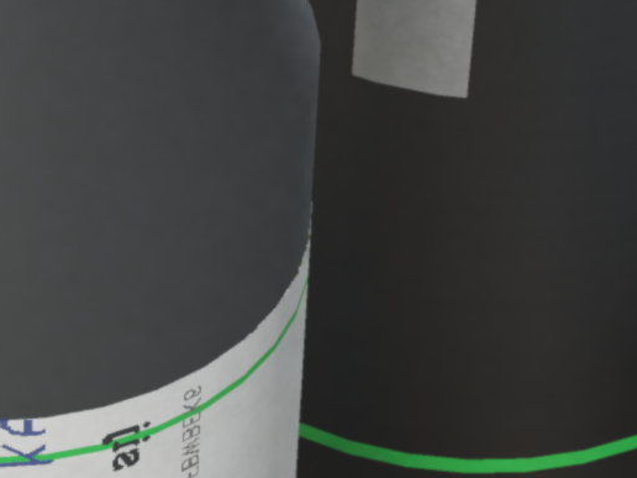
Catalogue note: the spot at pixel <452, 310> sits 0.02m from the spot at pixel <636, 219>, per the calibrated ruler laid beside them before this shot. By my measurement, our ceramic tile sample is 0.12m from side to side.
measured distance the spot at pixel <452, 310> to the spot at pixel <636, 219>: 0.02m
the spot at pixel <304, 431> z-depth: 0.35m
